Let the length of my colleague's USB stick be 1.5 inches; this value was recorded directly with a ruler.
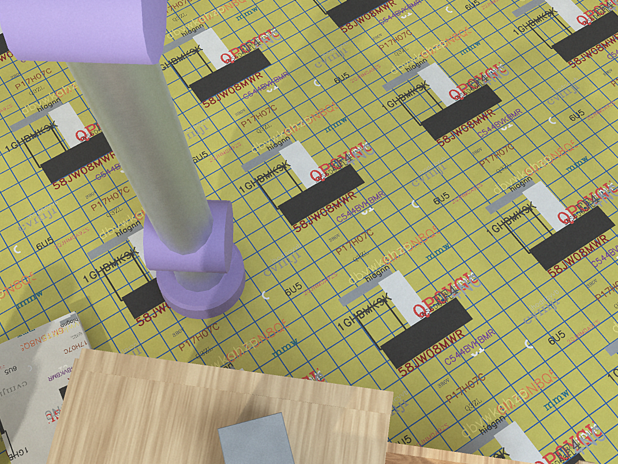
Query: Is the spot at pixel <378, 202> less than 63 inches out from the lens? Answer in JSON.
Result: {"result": true}
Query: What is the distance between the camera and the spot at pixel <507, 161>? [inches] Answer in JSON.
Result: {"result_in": 46}
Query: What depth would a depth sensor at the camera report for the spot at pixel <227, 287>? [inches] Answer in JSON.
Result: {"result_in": 42}
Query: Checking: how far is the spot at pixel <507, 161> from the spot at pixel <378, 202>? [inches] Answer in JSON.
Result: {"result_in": 7}
